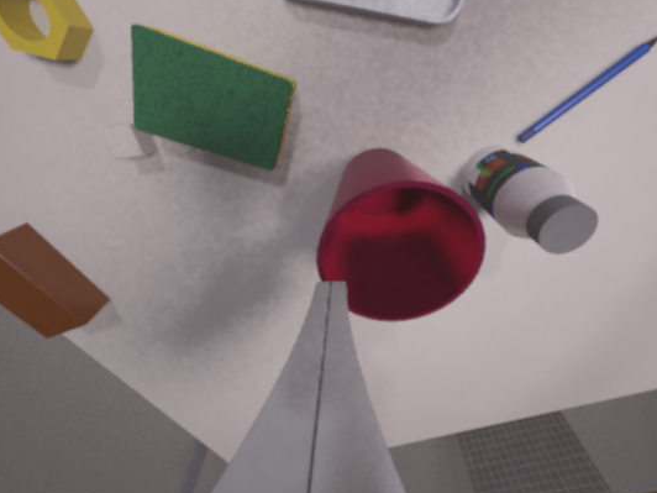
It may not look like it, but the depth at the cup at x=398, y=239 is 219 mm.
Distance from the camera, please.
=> 219 mm, as you mentioned.
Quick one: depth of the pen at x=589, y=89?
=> 187 mm.
